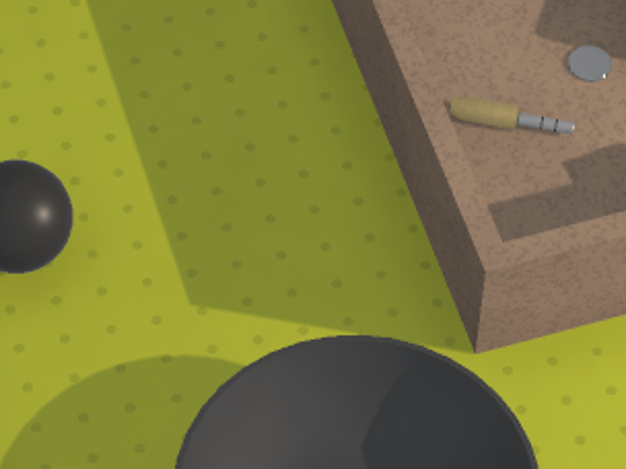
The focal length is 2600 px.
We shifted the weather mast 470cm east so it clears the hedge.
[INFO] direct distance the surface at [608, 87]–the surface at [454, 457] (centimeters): 25
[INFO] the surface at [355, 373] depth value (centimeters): 125
